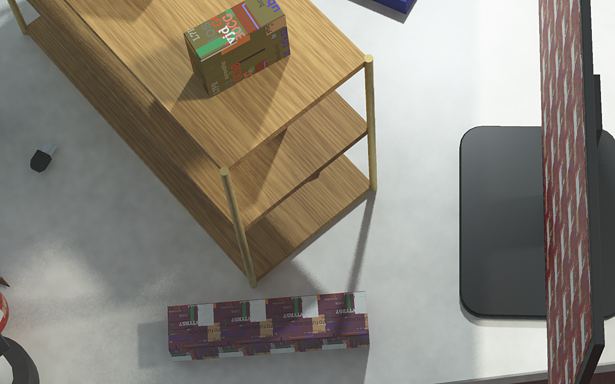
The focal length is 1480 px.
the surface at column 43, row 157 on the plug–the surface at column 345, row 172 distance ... 0.333 m.
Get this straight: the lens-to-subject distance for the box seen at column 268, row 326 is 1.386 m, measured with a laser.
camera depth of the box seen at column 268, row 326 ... 1.386 m.
